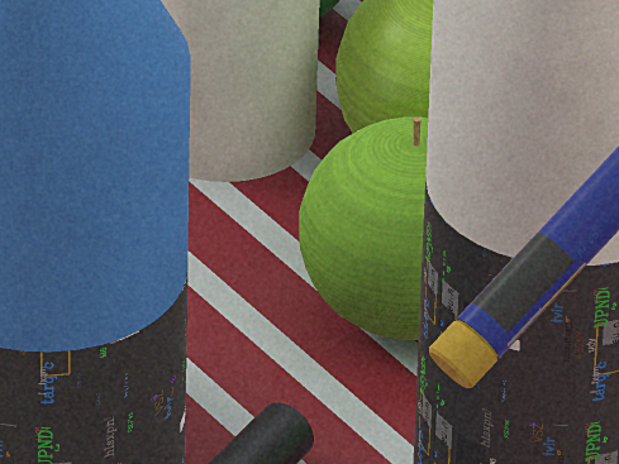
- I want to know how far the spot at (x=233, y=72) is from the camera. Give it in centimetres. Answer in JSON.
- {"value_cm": 221}
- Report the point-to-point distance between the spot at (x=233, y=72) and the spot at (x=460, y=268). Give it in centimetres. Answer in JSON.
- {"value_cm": 26}
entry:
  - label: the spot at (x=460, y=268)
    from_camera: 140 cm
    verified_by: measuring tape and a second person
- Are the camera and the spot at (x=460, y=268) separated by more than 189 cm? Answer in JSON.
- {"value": false}
